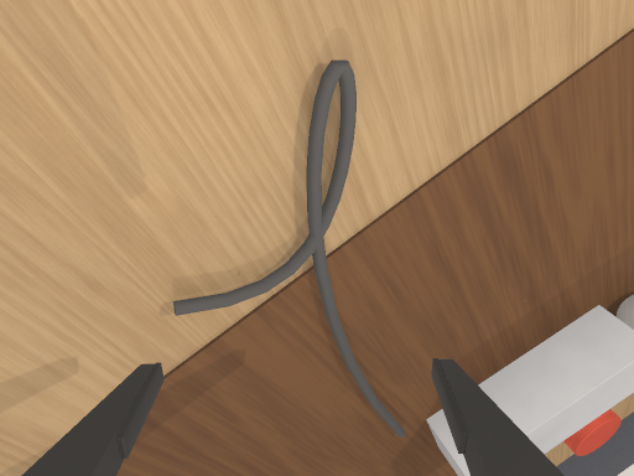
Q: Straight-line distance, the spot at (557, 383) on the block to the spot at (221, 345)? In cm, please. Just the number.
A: 22.1
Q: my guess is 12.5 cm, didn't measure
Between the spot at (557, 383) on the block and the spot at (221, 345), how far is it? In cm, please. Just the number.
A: 22.1
